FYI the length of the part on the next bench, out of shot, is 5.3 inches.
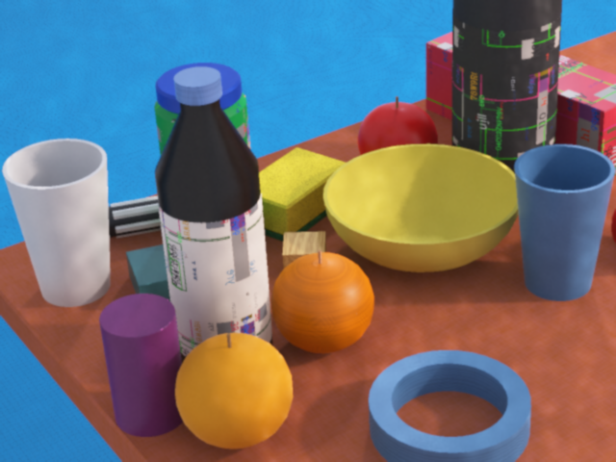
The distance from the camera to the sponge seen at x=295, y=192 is 42.9 inches.
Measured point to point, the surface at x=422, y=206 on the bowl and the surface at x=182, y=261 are 11.3 inches apart.
